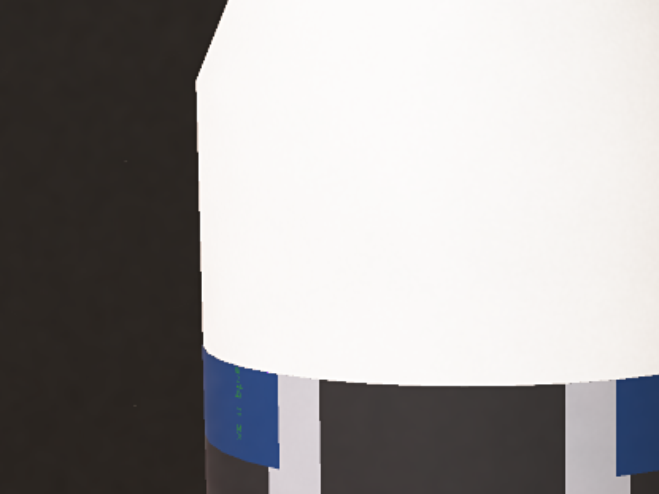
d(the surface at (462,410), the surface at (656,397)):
2.5 centimetres
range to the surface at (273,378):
29.6 centimetres
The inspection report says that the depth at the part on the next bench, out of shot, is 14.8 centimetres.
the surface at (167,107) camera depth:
305.1 centimetres
